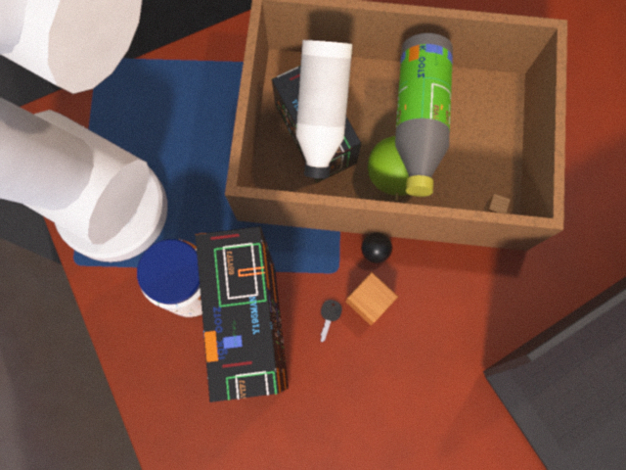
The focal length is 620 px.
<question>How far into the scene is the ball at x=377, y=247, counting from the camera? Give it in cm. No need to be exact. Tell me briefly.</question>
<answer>77cm.</answer>
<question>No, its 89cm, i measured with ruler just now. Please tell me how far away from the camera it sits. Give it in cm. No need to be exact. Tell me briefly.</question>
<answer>According to the information above, 89cm.</answer>
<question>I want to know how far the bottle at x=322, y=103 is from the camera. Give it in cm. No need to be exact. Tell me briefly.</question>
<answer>79cm from the camera.</answer>
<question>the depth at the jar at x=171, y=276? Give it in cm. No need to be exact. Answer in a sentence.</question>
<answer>The depth is 78cm.</answer>
